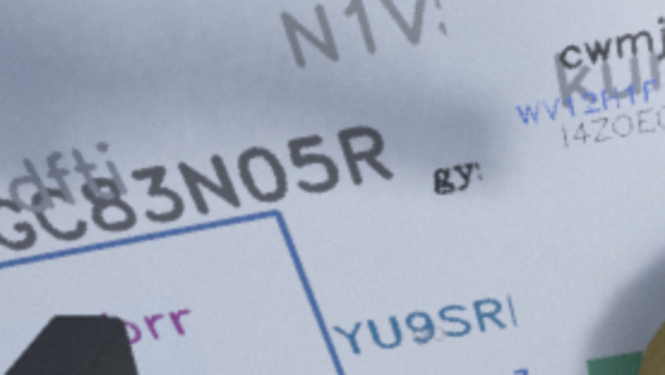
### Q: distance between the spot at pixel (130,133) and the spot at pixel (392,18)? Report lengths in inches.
My estimate is 2.2 in.

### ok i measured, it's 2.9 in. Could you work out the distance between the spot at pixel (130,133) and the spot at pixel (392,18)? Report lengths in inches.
I get 2.9 in.

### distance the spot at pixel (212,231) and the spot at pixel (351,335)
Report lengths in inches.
I get 2 in.

